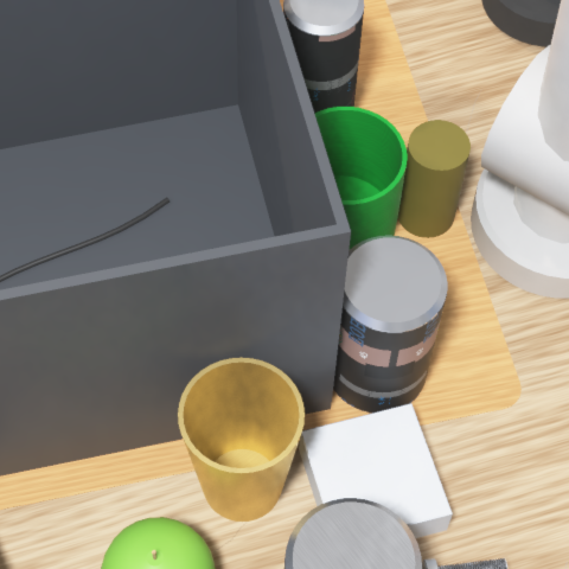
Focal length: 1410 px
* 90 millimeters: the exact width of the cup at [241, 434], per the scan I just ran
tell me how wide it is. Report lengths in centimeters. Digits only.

9

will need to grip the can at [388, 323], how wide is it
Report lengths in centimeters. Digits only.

7.2

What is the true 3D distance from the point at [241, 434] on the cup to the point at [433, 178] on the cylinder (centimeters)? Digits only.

27

